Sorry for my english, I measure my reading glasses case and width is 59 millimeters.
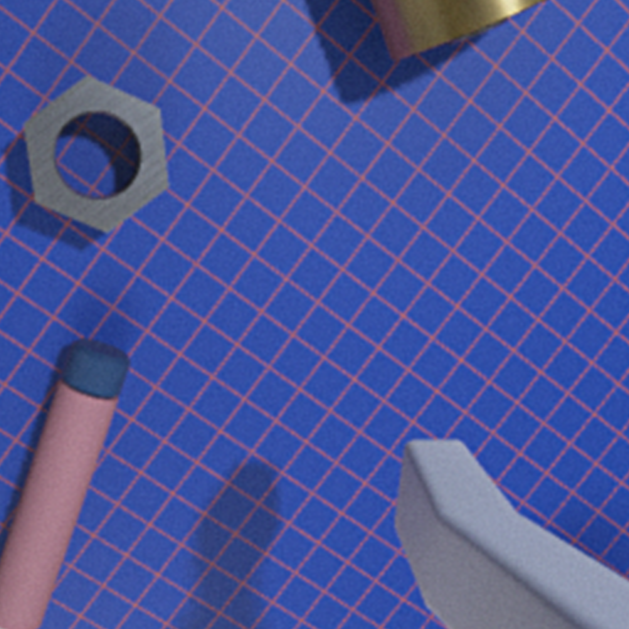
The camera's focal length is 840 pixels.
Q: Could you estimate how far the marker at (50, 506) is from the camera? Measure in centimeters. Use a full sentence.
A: Seen from the camera, the marker at (50, 506) lies at a depth of 16.6cm.
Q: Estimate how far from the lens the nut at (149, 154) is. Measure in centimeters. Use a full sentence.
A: In camera coordinates, the nut at (149, 154) has a depth of 15.7cm.
